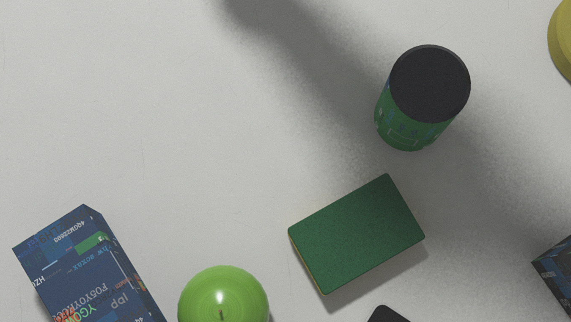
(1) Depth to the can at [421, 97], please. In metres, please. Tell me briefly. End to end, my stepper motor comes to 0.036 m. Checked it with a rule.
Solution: Relative to the camera, the can at [421, 97] sits at a depth of 0.65 m.
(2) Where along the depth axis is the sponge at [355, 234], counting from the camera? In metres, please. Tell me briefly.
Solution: The camera sees the sponge at [355, 234] at a depth of 0.723 m.
